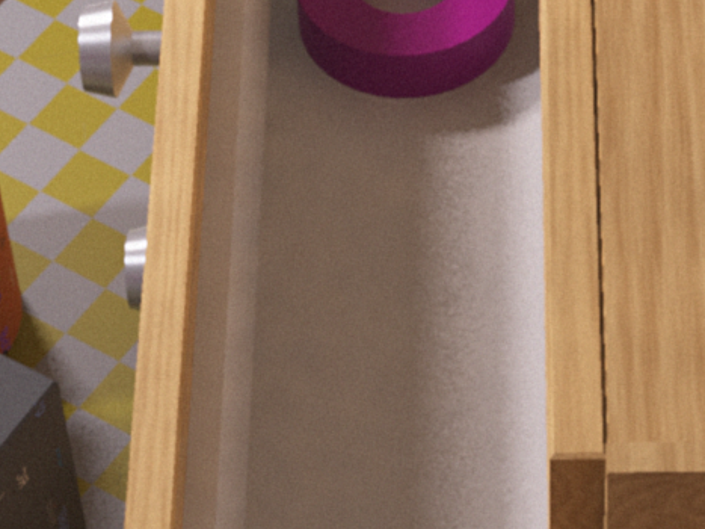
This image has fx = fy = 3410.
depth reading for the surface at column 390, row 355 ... 38 inches
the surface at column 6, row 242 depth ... 42 inches
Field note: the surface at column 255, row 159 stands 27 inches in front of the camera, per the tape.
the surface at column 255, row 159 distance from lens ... 27 inches
